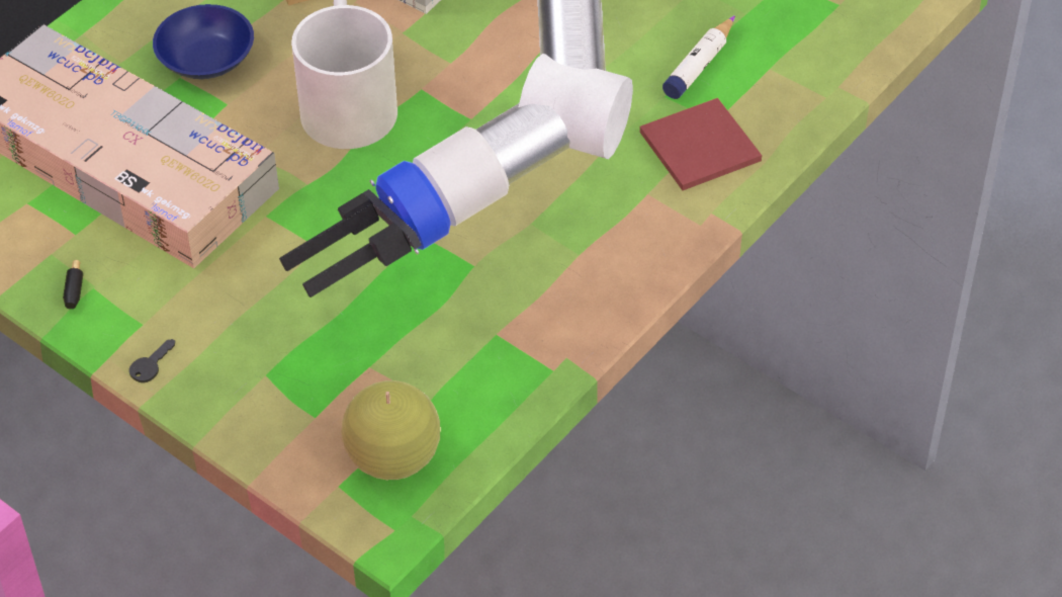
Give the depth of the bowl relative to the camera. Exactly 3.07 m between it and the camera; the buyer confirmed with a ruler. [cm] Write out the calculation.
Distance from the camera = 307.0 cm (your figure)
So the depth is 307.0 cm.
